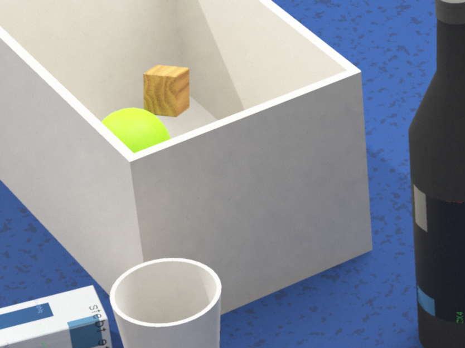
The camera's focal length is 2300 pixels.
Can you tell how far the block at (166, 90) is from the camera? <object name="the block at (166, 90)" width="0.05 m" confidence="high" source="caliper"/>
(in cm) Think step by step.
Real size ≈ 5.0 cm (your figure)
Endpoints: (144, 91), (189, 91)
Size in pixels = 189 - 144 = 45 px
Distance = focal length * real size / size in pixels = 2300 * 5.0 / 45 = 255.6 cm
